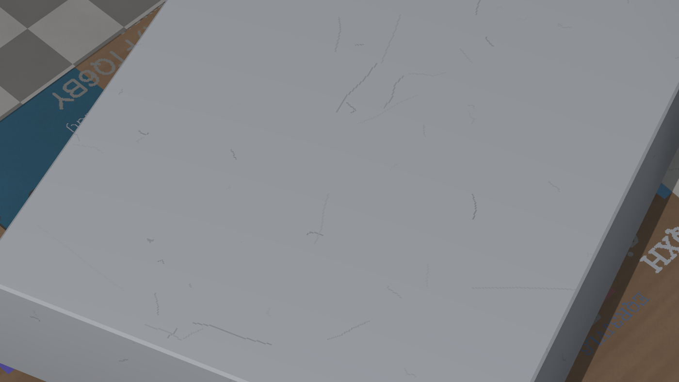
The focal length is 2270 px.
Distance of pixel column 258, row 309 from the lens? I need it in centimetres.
approximately 60.1 cm
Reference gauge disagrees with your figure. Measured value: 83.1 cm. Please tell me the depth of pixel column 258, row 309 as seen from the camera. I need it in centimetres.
83.1 cm
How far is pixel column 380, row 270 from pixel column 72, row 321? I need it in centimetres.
approximately 11.5 cm
